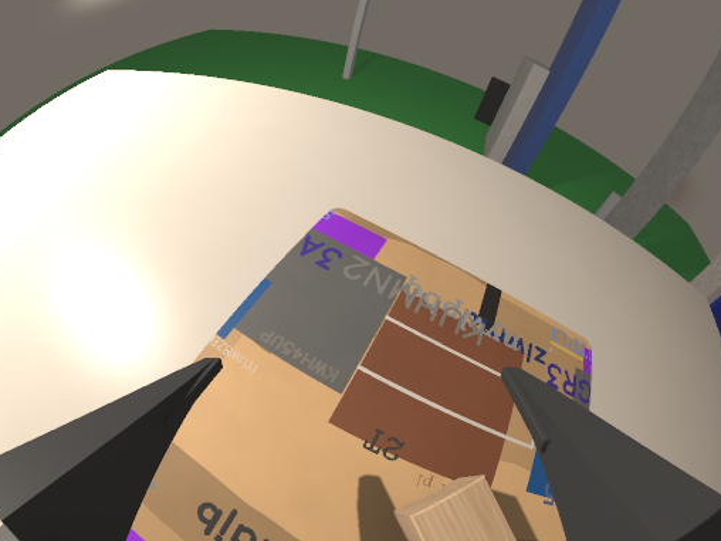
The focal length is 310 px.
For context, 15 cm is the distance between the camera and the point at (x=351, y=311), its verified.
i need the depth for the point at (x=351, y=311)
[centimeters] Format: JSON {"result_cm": 15}
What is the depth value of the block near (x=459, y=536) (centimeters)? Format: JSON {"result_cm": 7.3}
